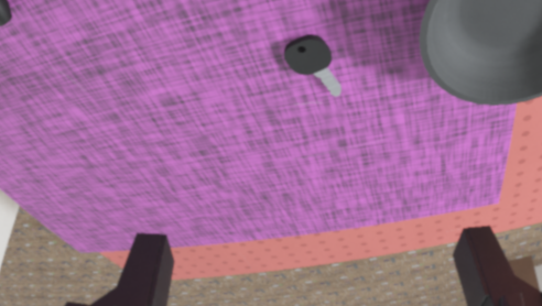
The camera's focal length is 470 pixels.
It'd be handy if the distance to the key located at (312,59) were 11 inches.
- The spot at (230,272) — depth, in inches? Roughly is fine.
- ~17 inches.
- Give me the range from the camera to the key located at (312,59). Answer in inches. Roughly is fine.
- ~8 inches.
